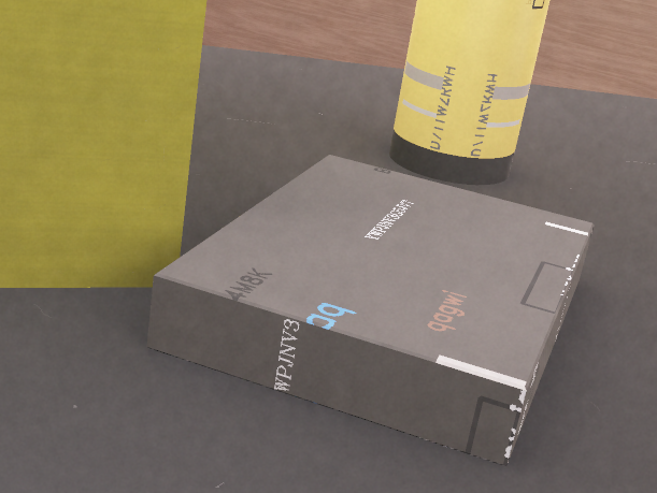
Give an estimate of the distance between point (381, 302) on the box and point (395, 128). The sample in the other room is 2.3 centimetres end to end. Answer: That's roughly 24.7 centimetres.
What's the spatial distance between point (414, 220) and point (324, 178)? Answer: That's roughly 5 centimetres.
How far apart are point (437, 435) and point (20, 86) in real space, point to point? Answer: Estimated: 17.3 centimetres.
